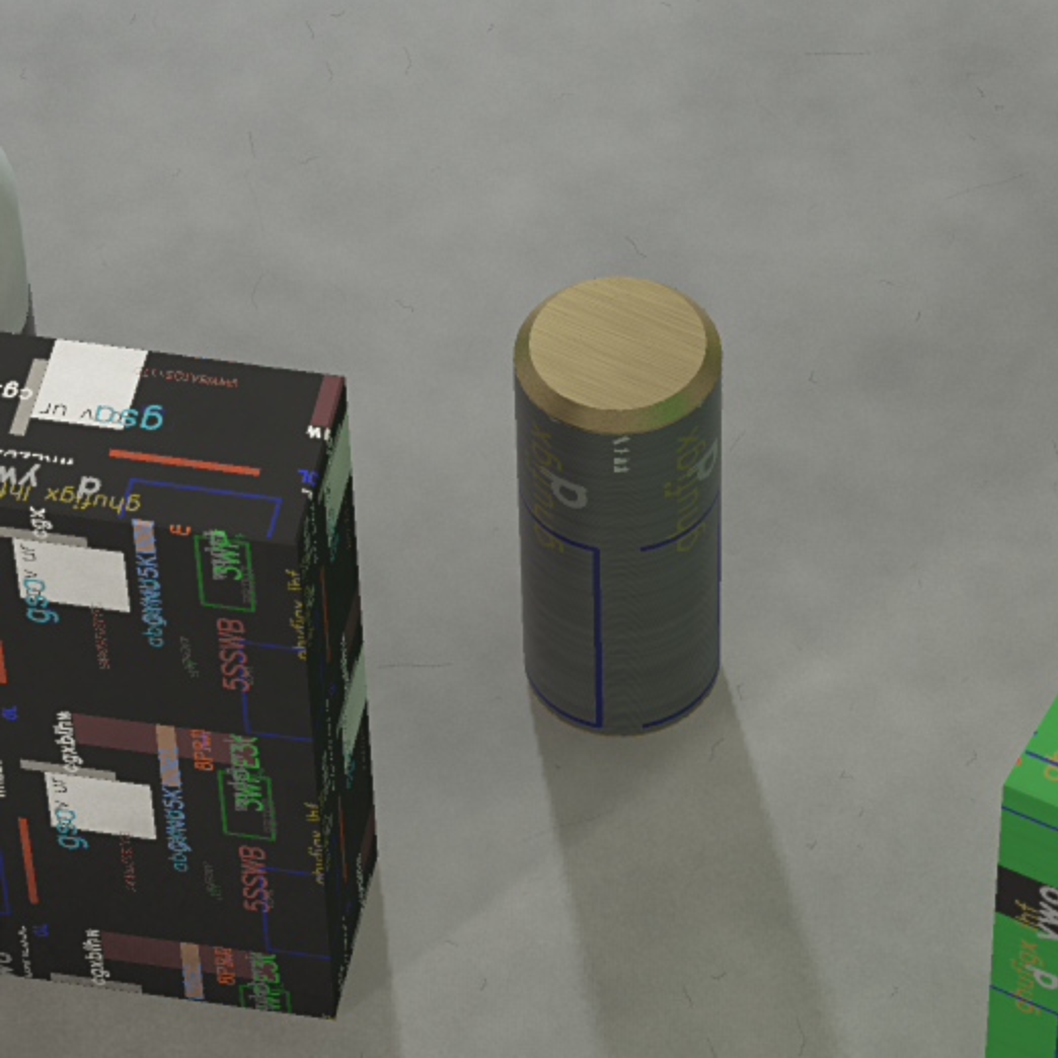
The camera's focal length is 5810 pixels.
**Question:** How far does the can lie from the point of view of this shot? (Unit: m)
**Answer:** 1.48 m

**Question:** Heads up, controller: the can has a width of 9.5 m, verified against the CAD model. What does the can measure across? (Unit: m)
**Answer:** About 0.05 m, going by the photo. Is 9.5 m a typo?

